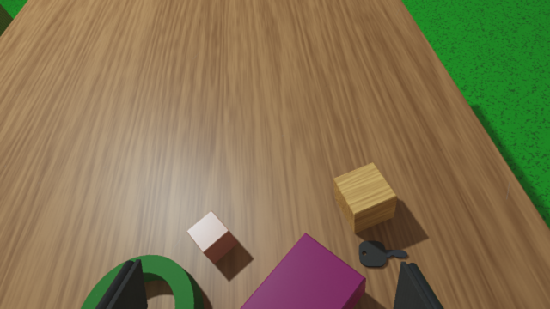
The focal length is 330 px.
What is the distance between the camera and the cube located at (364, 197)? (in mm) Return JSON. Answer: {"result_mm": 293}
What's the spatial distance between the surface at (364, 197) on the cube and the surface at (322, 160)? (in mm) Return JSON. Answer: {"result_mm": 92}
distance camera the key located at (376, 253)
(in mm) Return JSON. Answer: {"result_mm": 300}
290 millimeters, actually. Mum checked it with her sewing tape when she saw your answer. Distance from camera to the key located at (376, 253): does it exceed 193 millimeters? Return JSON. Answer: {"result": true}
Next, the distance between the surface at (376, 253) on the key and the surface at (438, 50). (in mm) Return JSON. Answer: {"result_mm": 1371}
